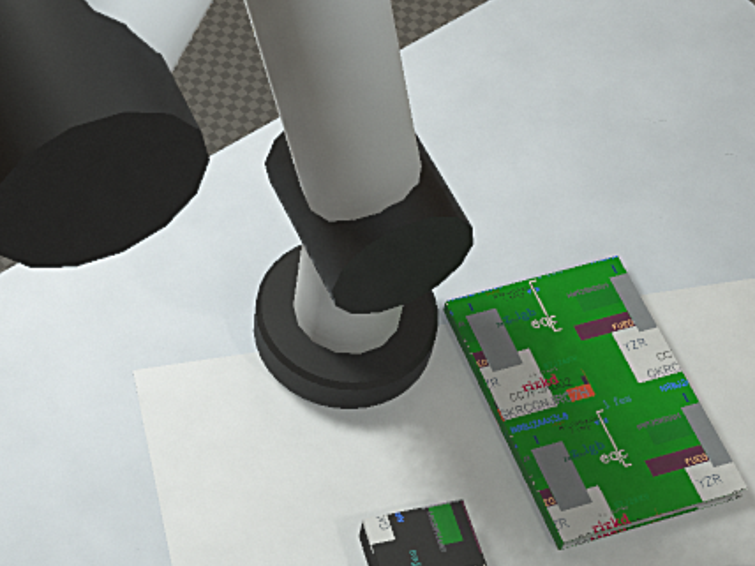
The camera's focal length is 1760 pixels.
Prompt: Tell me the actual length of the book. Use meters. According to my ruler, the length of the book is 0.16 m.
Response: 0.16 m

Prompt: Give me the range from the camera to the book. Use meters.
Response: Roughly 0.98 m

